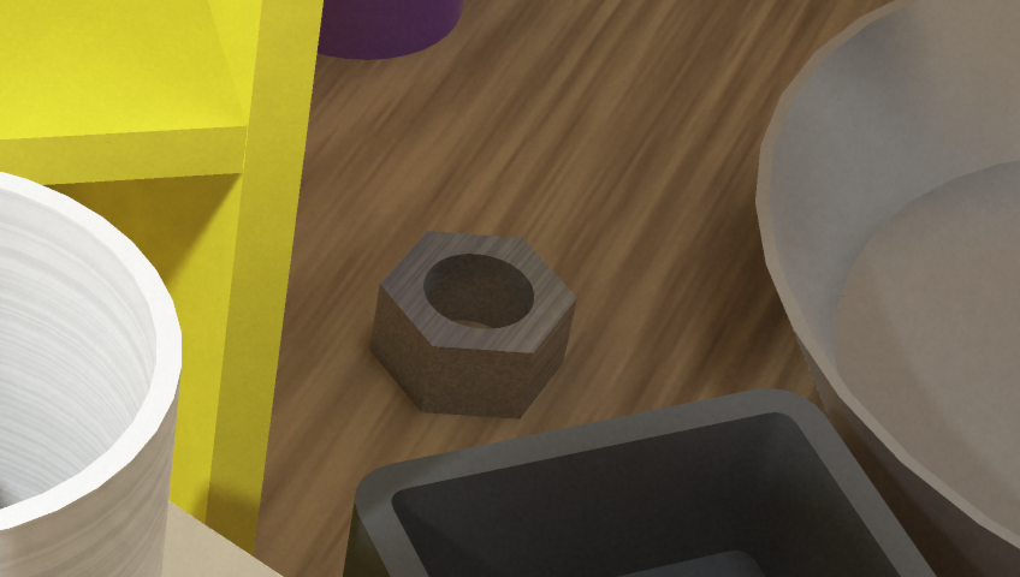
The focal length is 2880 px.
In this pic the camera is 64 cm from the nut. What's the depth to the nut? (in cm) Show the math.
Depth = 64.0 cm (from the question)
No estimate is needed, so the answer is 64.0 cm.
